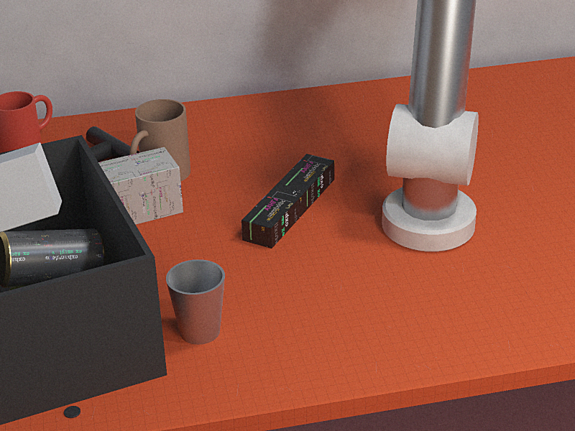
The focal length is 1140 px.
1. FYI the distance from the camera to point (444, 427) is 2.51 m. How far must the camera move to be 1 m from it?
1.51 m
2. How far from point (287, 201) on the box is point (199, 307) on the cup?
0.3 m
